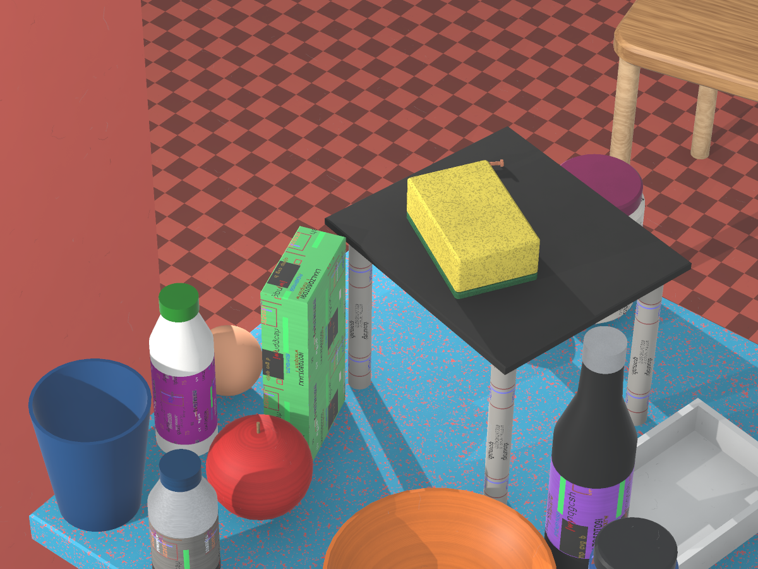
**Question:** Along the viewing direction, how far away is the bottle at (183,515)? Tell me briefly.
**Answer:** Around 1.67 m.

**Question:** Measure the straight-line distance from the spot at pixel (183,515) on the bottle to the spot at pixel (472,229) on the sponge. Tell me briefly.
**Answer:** About 0.3 m.

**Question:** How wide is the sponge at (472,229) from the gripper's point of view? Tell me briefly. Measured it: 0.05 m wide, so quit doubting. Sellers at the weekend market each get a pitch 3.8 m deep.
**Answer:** 0.05 m wide.

